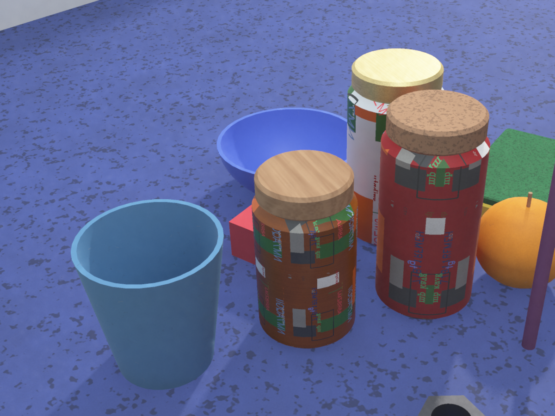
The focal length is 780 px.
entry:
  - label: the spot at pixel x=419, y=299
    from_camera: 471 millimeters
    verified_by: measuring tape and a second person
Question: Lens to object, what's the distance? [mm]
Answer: 471

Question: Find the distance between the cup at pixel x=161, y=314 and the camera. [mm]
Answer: 403

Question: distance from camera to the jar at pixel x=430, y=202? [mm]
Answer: 432

